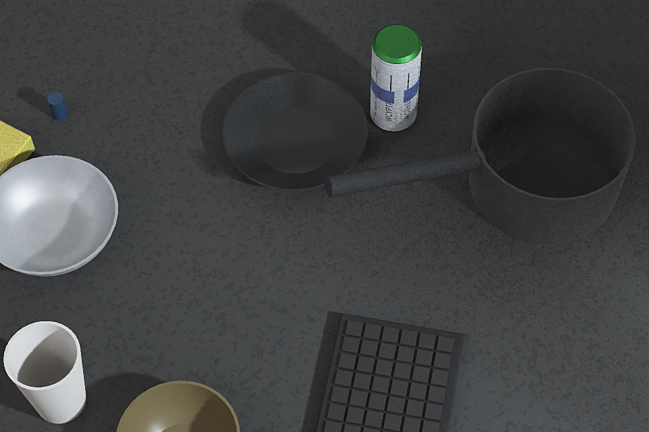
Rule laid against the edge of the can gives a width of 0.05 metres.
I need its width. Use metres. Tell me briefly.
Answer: 0.05 metres
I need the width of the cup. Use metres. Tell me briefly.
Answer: 0.07 metres wide.
